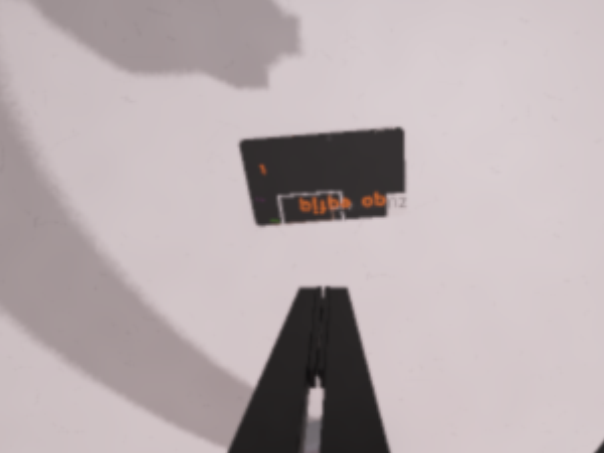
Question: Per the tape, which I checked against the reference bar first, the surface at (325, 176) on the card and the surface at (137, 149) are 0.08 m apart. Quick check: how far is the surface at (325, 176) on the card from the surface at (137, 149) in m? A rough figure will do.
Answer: 0.08 m

